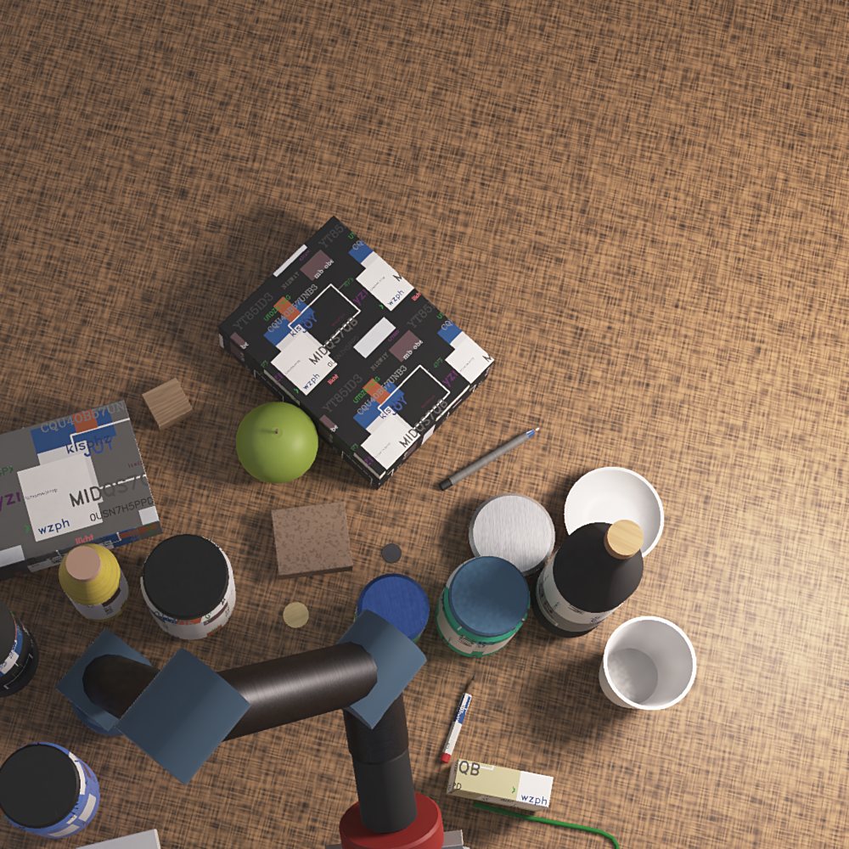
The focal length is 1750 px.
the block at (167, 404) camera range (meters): 1.73
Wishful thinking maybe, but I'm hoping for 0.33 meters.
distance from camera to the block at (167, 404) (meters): 1.73
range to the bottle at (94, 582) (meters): 1.56
